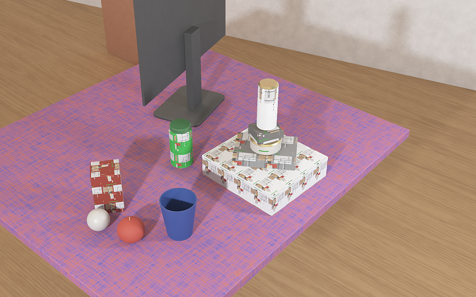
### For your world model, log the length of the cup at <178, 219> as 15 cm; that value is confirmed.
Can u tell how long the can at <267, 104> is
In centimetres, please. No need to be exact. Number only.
16

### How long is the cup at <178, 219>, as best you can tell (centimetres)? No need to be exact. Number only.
15

